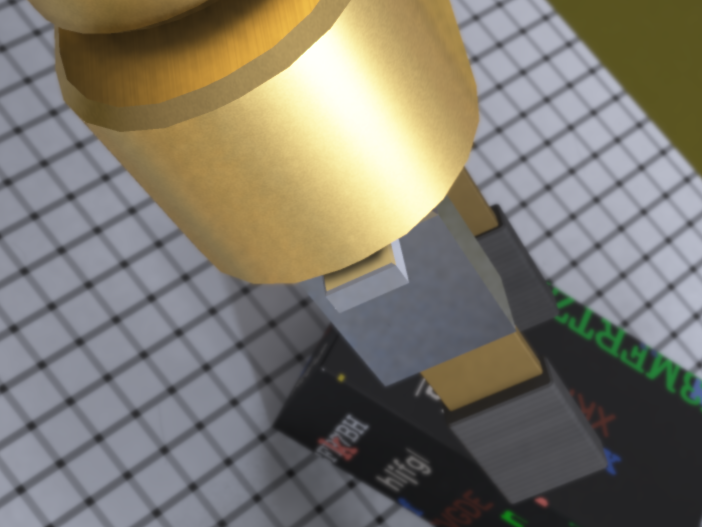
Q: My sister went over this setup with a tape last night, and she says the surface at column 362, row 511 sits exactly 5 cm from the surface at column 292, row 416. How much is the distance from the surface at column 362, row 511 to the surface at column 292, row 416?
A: 5 cm
